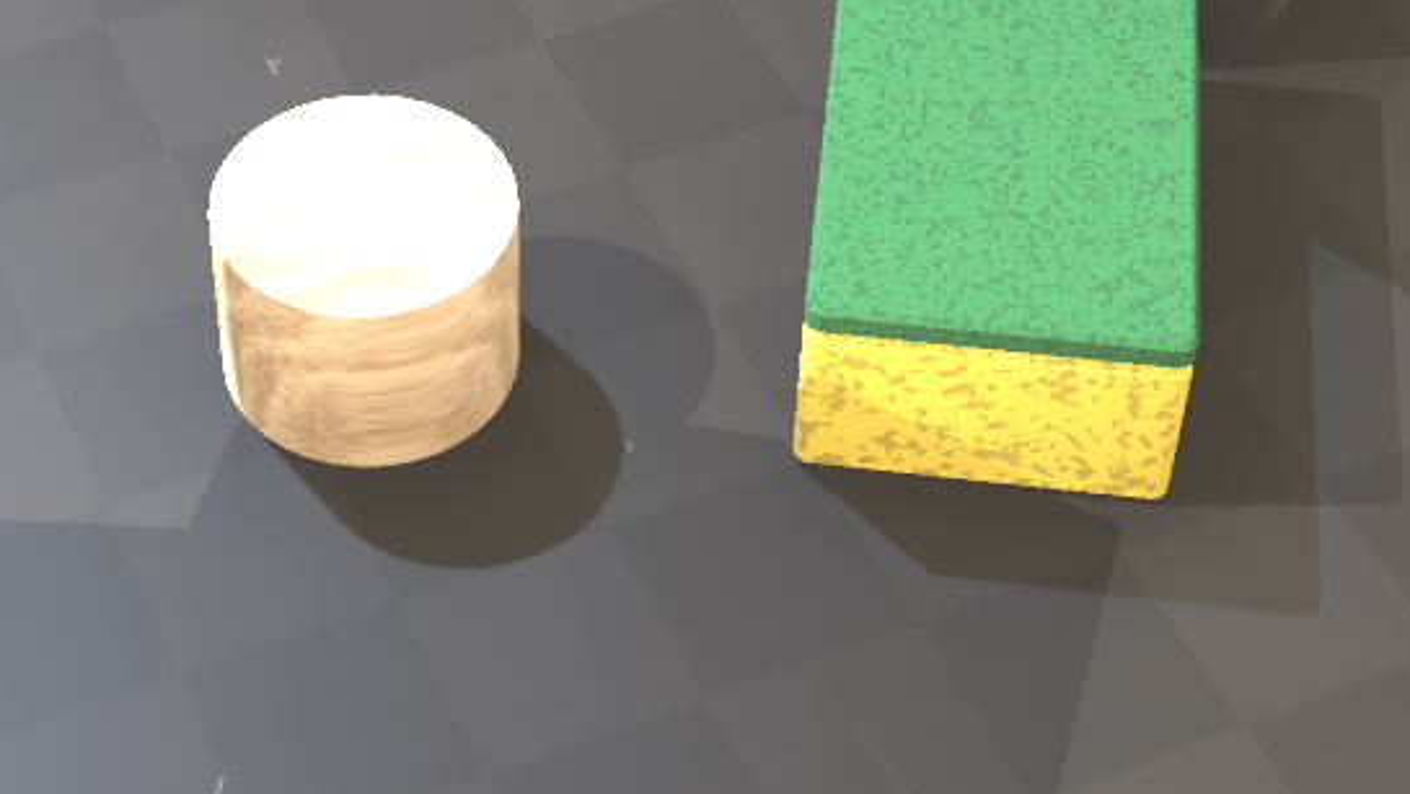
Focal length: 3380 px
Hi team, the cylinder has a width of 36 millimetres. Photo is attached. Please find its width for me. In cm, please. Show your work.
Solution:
Real size ≈ 3.6 cm (as stated)
Answer: 3.6 cm
